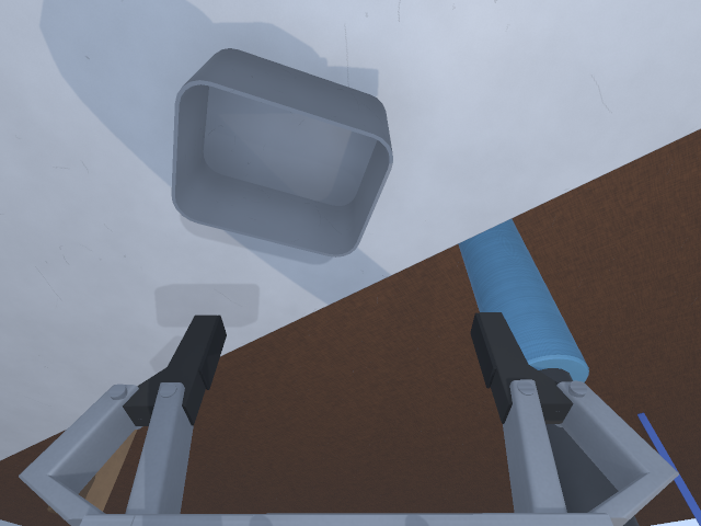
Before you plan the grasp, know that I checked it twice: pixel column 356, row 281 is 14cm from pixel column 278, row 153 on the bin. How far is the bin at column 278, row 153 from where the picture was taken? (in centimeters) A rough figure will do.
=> 29cm
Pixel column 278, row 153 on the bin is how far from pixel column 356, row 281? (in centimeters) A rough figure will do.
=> 14cm
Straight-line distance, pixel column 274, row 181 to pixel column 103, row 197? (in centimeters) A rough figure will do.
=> 14cm
